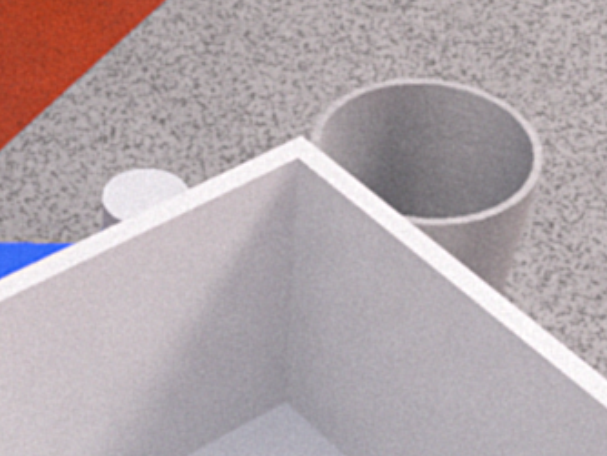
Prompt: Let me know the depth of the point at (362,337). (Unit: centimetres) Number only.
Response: 82.3

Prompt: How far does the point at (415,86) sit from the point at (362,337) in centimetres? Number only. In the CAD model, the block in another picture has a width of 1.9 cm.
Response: 10.6

